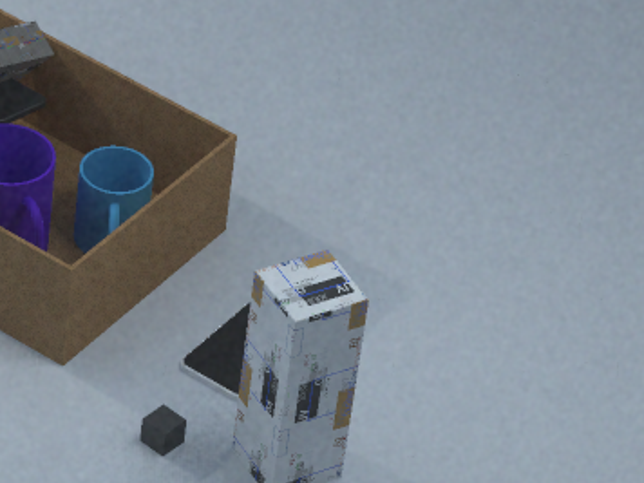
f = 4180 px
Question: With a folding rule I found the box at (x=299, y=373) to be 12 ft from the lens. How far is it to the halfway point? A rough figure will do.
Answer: 6 ft

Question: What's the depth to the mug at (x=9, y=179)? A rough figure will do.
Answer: 13 ft

